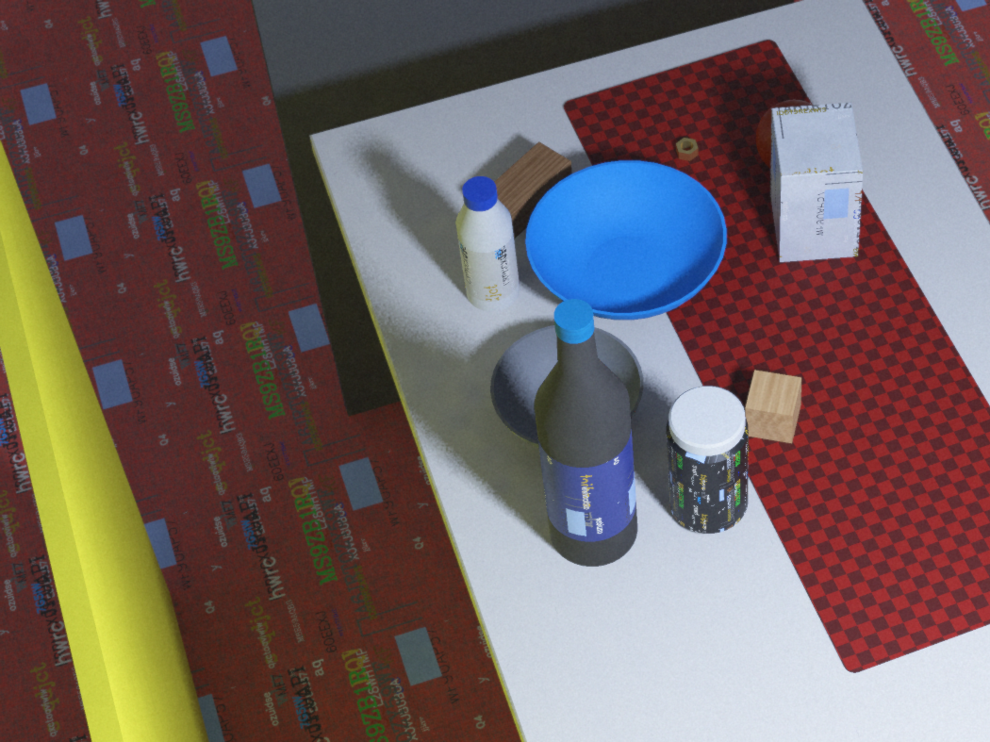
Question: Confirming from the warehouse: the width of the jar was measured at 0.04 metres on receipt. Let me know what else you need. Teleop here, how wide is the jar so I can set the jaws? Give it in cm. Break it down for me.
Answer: True size = 4.0 cm (given)
There's nothing to calculate: the width is 4.0 cm.
